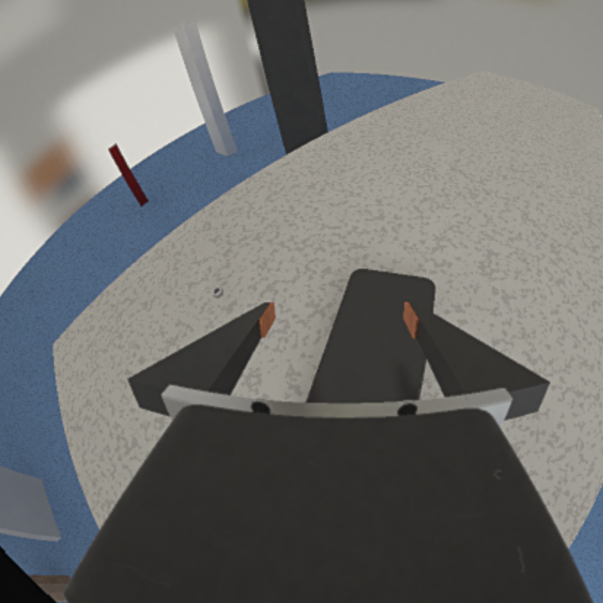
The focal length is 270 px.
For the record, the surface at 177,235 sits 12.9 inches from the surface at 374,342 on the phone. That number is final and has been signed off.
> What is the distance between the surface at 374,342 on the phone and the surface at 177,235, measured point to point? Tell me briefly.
12.9 inches, going by the figure you gave.
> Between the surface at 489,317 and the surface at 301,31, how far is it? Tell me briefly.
65.4 inches
